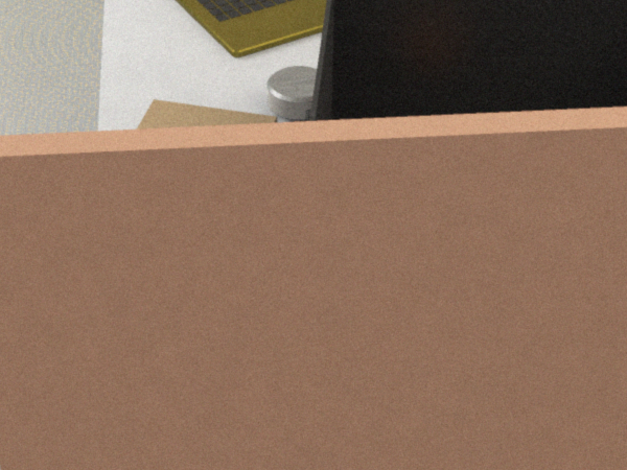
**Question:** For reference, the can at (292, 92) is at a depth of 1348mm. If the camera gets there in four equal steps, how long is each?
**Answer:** 337mm

